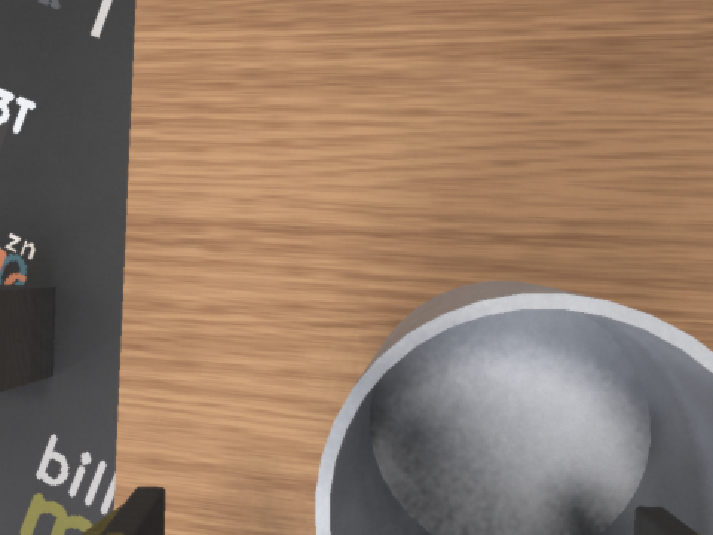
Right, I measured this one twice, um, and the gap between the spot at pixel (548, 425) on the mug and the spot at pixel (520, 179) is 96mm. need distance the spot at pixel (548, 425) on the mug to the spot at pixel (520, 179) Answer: 96mm.
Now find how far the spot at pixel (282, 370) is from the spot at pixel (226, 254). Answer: 55mm.
